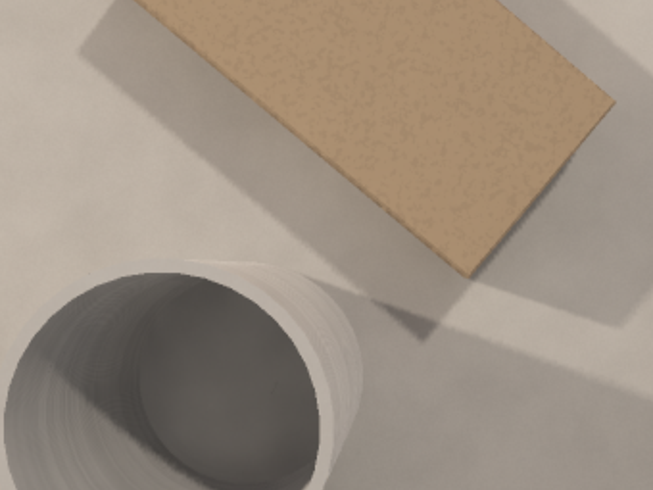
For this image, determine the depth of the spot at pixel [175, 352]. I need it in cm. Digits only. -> 23.5
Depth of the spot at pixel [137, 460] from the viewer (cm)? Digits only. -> 21.4
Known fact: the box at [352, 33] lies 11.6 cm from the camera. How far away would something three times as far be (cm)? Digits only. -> 34.8
